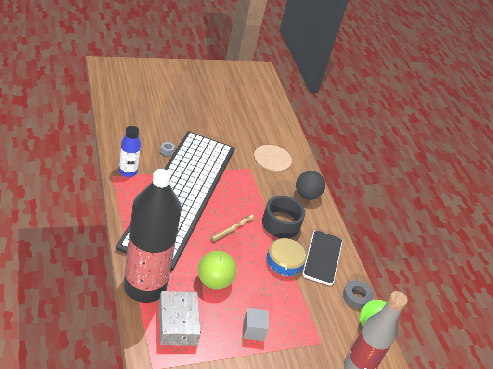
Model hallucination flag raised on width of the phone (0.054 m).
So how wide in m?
0.07 m
